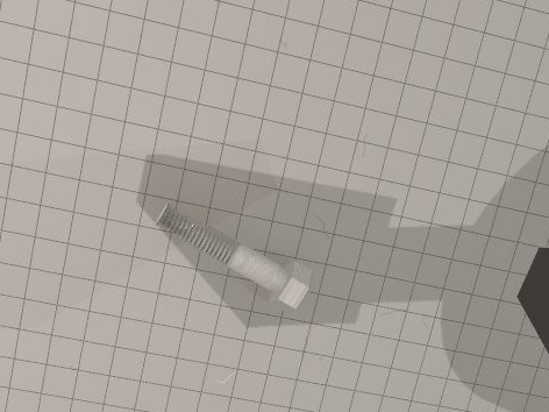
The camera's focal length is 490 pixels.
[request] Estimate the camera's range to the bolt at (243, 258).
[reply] That's 13.5cm.
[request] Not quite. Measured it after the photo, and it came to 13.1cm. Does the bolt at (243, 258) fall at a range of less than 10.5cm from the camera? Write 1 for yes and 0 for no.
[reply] 0
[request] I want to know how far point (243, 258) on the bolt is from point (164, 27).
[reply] It comes to 6.6cm.
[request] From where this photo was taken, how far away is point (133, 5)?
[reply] 12.8cm from the camera.
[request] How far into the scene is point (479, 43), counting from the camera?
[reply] 14cm.
